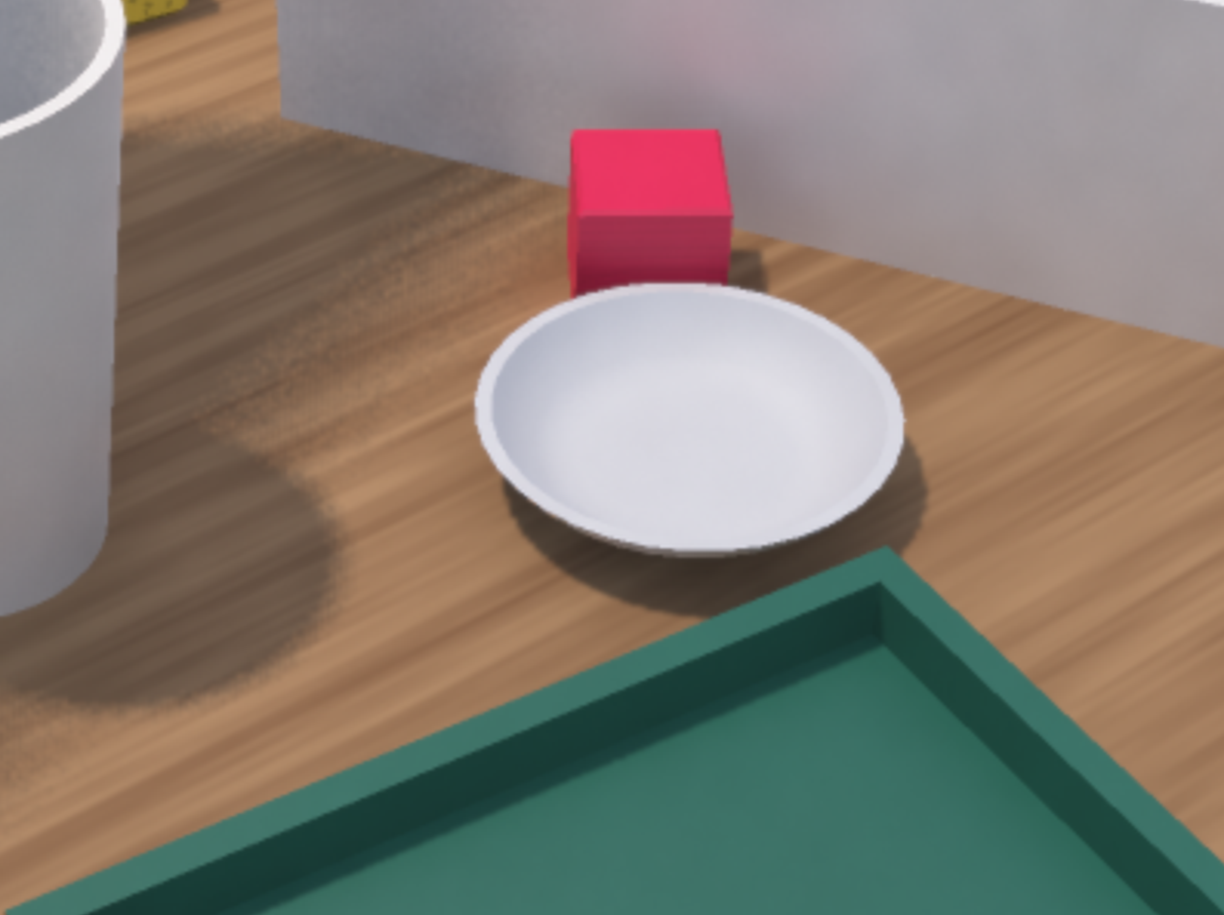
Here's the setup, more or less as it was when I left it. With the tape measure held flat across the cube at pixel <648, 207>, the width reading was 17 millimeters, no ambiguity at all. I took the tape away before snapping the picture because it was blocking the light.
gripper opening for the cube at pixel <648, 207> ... 17 millimeters
